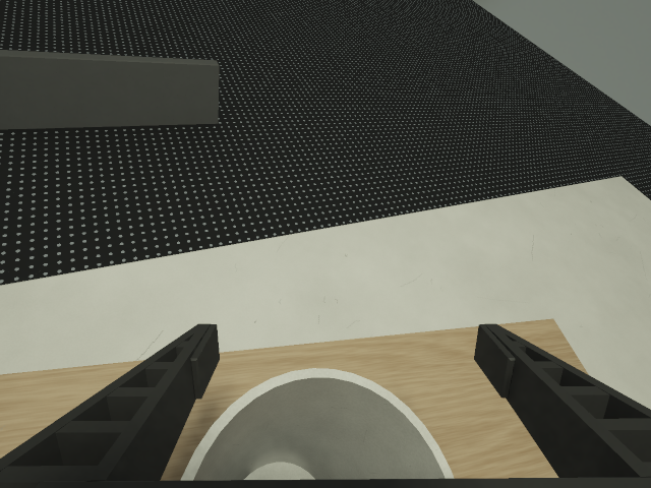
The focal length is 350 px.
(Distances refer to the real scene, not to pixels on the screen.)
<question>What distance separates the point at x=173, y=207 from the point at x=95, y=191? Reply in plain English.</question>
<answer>Straight-line distance, the point at x=173, y=207 to the point at x=95, y=191: 29 cm.</answer>
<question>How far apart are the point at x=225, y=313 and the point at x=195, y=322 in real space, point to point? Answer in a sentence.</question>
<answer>The point at x=225, y=313 and the point at x=195, y=322 are 1.8 cm apart.</answer>
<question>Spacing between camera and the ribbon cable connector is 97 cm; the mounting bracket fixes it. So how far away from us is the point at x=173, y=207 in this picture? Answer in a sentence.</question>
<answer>The range from the camera to the point at x=173, y=207 is 139 cm.</answer>
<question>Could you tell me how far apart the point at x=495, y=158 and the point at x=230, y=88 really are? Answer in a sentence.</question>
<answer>A string stretched from the point at x=495, y=158 to the point at x=230, y=88 would measure 171 cm.</answer>
